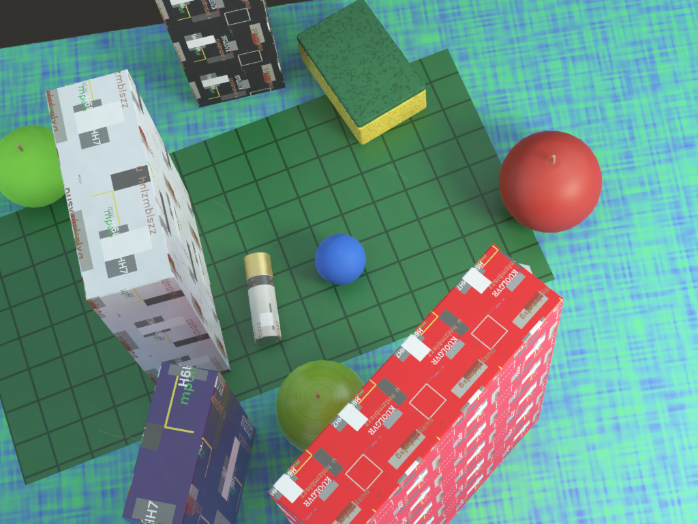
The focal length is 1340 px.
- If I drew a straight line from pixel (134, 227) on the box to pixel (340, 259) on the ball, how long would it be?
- 21.9 centimeters
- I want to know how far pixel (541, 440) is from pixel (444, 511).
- 11.5 centimeters
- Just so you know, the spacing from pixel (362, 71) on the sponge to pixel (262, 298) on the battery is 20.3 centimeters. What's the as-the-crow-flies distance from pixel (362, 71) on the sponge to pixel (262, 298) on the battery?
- 20.3 centimeters
